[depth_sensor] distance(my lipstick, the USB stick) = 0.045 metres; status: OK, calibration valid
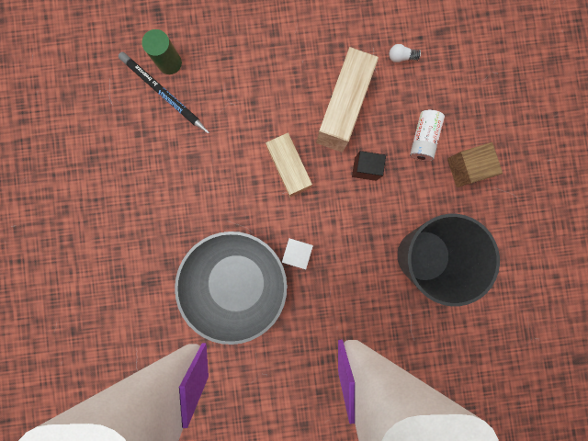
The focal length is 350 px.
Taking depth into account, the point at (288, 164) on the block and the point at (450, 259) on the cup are 0.208 metres apart.
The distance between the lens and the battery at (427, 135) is 0.383 metres.
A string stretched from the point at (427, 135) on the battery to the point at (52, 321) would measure 0.462 metres.
